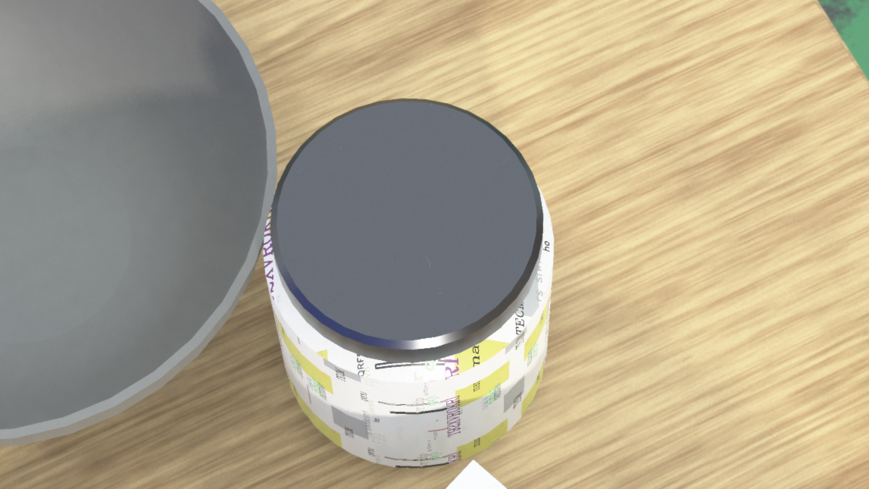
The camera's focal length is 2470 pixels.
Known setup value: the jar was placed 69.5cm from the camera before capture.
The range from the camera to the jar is 69.5cm.
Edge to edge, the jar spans 8.2cm.
